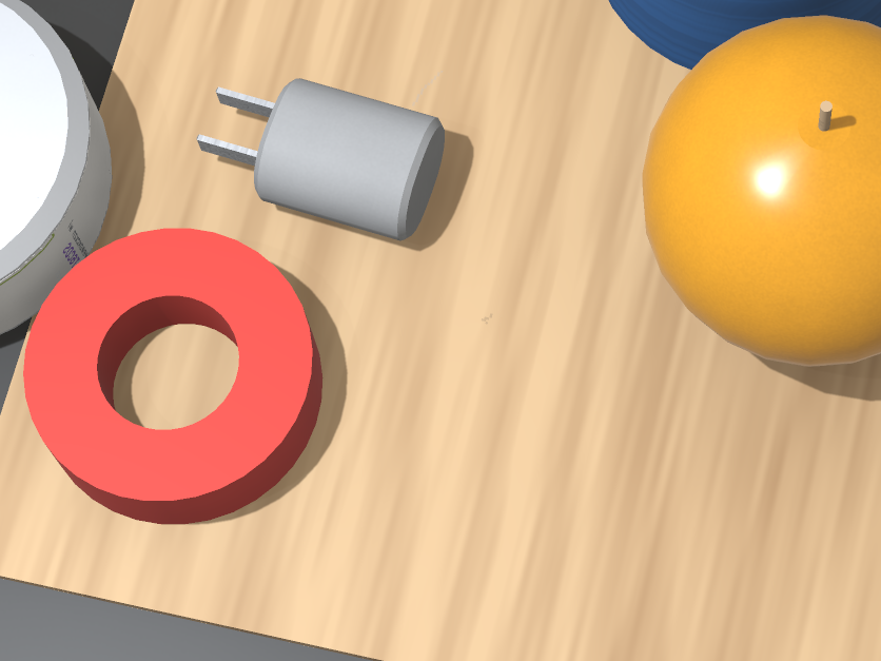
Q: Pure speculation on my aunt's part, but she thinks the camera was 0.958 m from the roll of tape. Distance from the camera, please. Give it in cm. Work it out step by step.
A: Real span ≈ 6.4 cm
Edges: (46, 444), (301, 308)
Apparent span = √((301 - 46)² + (444 - 308)²) = 289 px
Focal length ≈ 2820 px
Depth = focal length × real span / apparent span = 2820 × 6.4 / 289 = 62.4 cm
